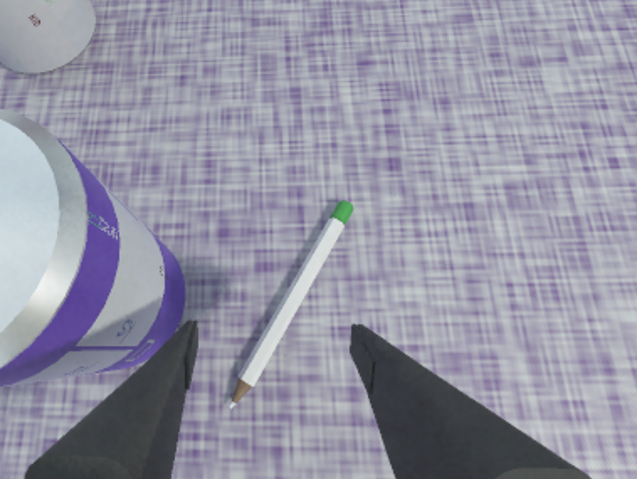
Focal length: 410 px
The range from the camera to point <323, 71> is 0.234 meters.
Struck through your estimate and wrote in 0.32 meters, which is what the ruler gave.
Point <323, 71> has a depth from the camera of 0.32 meters.
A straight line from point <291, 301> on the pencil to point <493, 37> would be 0.261 meters long.
